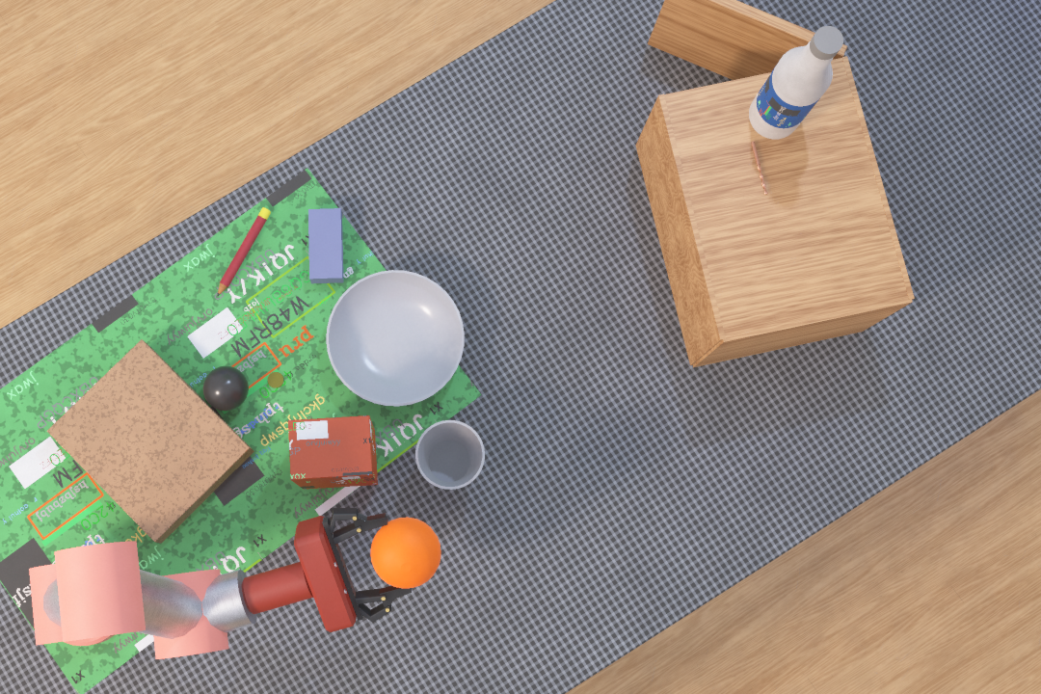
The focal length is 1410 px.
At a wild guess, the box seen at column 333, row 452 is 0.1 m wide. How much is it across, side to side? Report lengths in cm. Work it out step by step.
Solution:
Distance ≈ 162.0 cm
Opposite edges: (289, 455), (375, 450)
Size in the image = √((375 - 289)² + (455 - 450)²) = 86 px
Real size = distance × size in the image / focal length = 162.0 × 86 / 1410 = 9.9 cm
